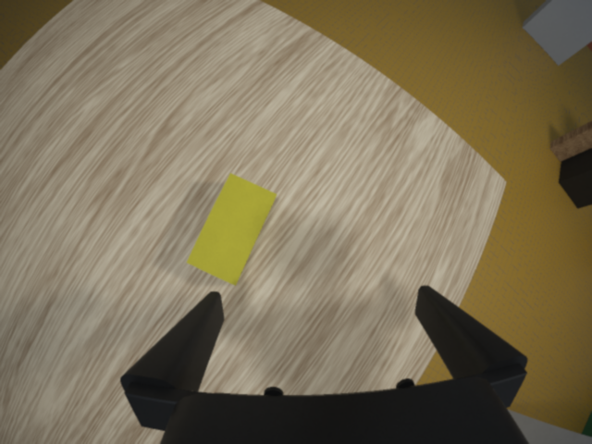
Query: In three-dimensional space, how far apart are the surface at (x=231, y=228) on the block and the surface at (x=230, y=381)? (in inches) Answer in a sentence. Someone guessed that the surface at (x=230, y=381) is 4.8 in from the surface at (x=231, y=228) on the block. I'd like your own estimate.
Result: As the crow flies, the surface at (x=231, y=228) on the block to the surface at (x=230, y=381) is 4.2 in.
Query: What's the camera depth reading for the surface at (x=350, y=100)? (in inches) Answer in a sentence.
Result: Along the camera's viewing axis, the surface at (x=350, y=100) is 9.8 in out.
